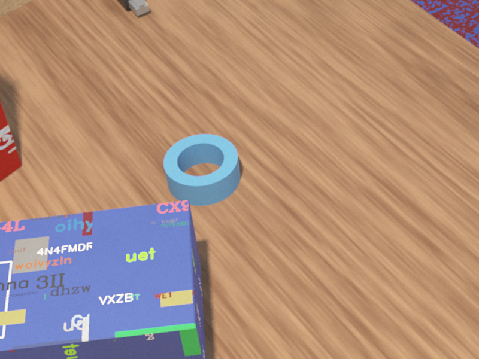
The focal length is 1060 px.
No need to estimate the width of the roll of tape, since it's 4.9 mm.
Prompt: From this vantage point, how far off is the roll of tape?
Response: 69.6 centimeters.

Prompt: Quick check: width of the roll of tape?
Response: I think there's been a mix-up: it looks like 4.9 centimeters, not 4.9 mm.

